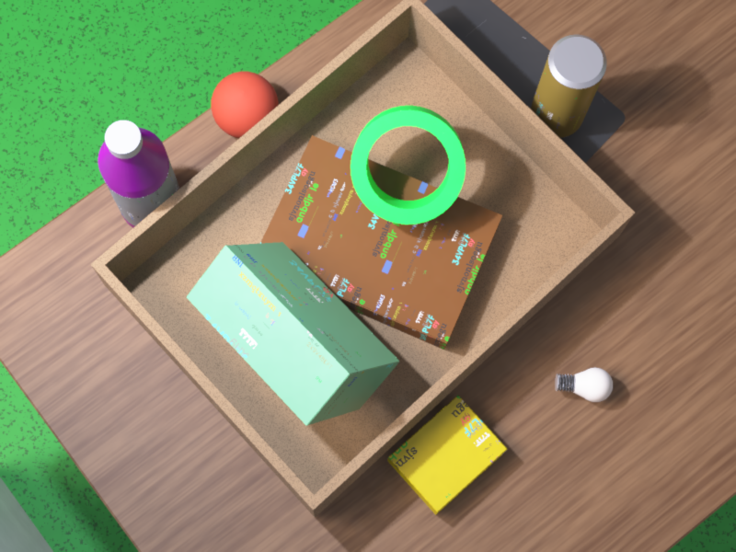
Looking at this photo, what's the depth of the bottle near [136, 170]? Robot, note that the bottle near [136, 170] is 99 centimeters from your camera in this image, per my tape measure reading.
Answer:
99 centimeters
